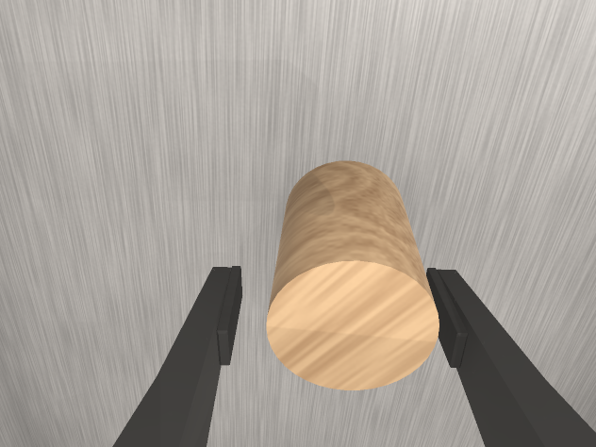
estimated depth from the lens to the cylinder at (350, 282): 8 centimeters
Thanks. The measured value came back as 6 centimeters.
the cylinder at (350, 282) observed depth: 6 centimeters
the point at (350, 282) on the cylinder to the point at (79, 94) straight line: 6 centimeters
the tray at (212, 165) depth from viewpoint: 9 centimeters
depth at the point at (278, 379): 12 centimeters
